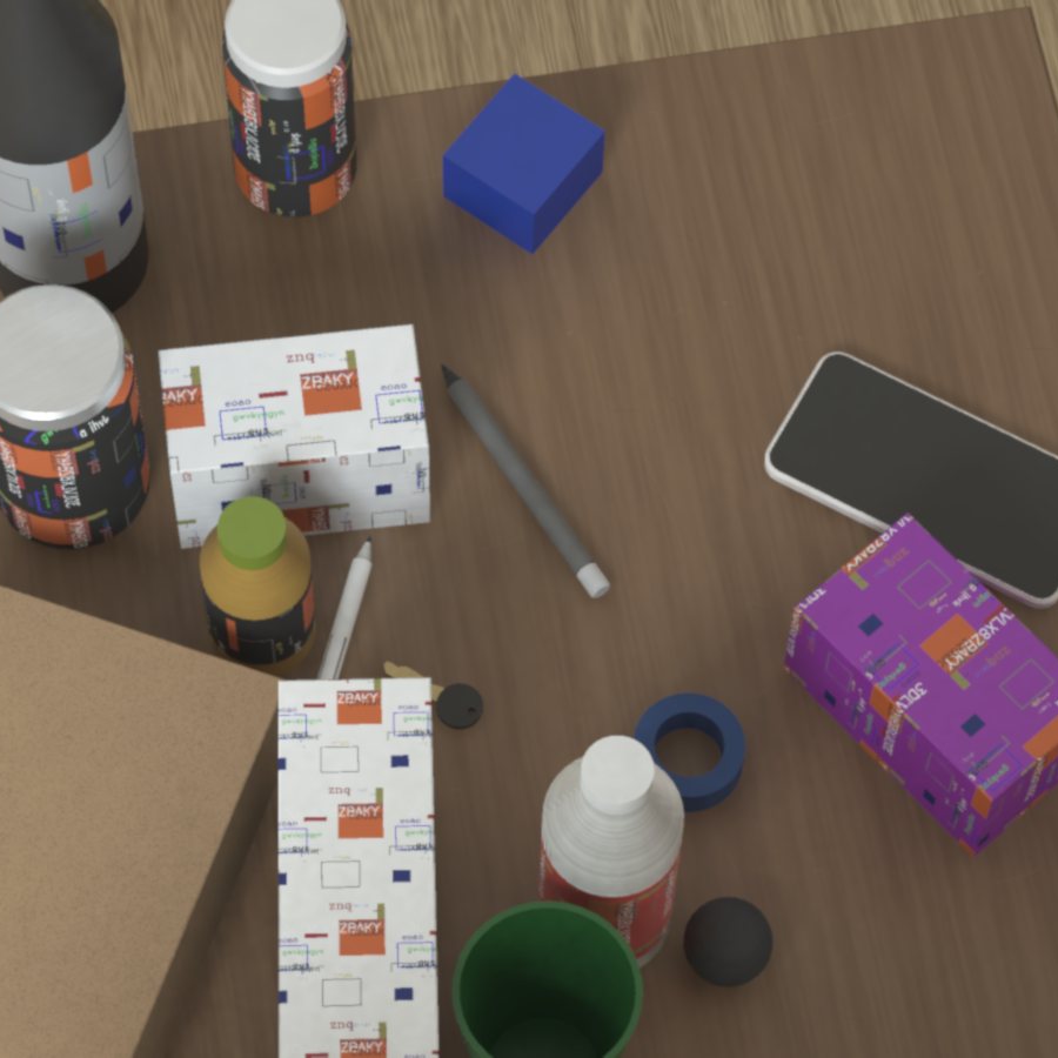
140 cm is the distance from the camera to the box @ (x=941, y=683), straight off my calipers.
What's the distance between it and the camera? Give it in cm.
140 centimetres.
